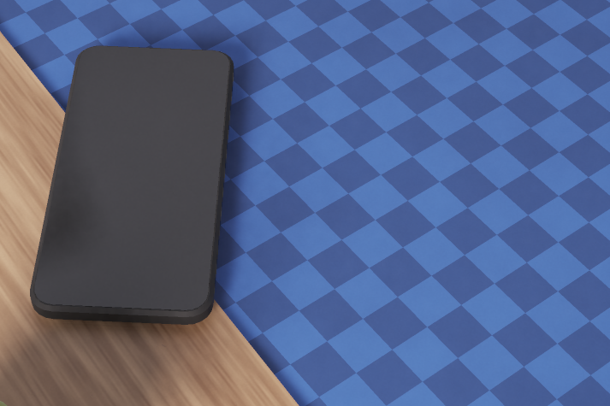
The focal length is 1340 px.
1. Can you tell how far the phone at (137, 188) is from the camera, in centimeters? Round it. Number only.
54
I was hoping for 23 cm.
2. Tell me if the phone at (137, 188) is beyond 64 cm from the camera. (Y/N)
N
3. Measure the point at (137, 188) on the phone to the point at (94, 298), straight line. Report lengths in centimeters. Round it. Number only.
6
